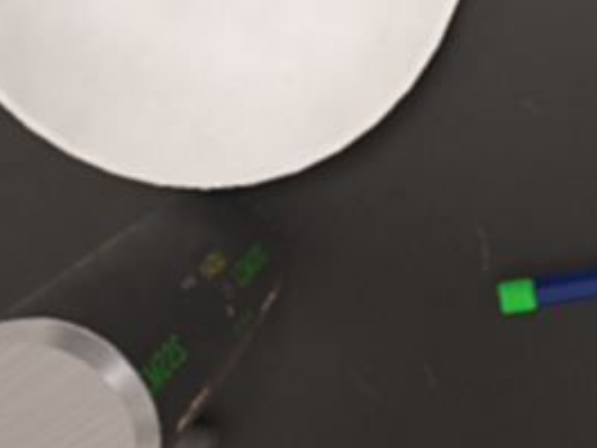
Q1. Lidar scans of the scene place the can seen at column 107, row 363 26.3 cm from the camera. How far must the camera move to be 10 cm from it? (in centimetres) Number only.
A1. 16.3

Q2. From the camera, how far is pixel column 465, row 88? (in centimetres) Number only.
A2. 38.7

